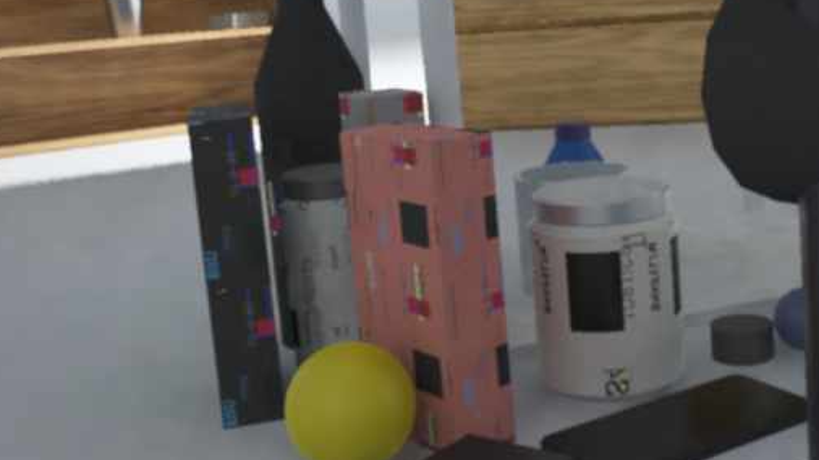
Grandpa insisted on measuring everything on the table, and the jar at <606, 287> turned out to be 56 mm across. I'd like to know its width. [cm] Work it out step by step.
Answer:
Real span = 5.6 cm (as stated)
No estimate is needed, so the answer is 5.6 cm.
